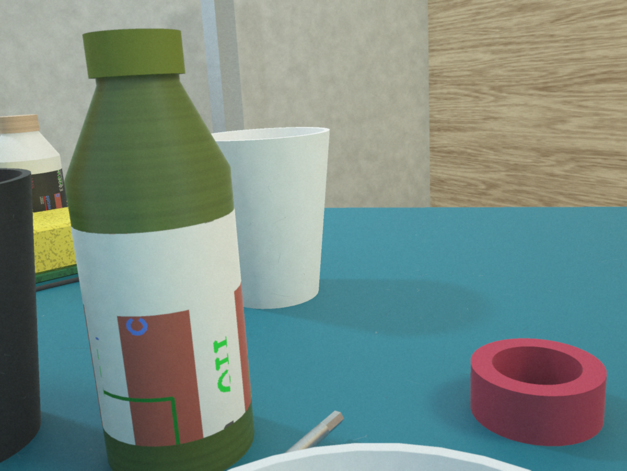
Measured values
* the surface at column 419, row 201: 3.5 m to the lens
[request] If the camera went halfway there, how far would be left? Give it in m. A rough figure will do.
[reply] 1.75 m
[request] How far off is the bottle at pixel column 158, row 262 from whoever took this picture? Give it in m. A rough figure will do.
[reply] 0.18 m
